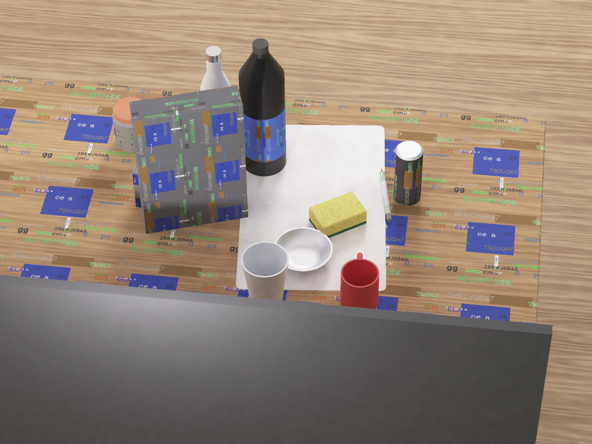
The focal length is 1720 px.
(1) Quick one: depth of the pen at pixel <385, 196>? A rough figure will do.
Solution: 336 centimeters
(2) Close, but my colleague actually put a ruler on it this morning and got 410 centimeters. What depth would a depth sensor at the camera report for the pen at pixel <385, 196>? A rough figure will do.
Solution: 410 centimeters
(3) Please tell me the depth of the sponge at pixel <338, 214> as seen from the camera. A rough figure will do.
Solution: 402 centimeters
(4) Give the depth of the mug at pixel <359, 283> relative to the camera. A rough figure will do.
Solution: 391 centimeters
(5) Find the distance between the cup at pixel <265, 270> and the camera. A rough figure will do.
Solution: 390 centimeters
